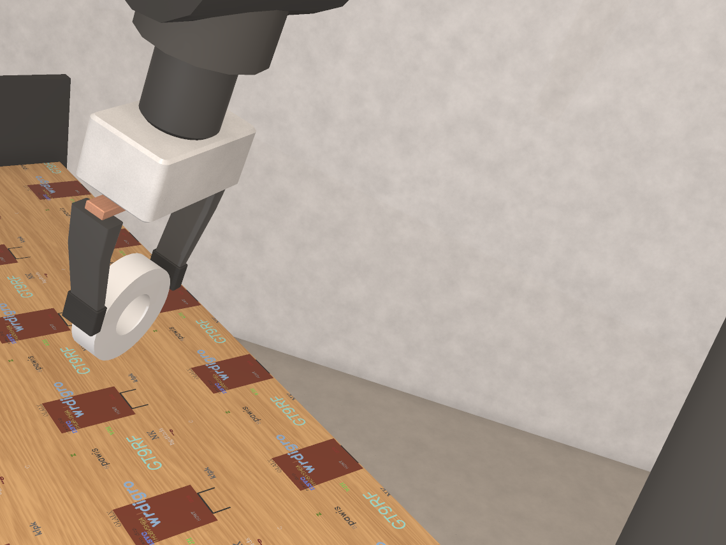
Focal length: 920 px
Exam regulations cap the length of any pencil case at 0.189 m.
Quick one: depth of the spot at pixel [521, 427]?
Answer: 2.63 m, roughly.
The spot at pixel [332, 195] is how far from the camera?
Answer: About 2.502 m from the camera.
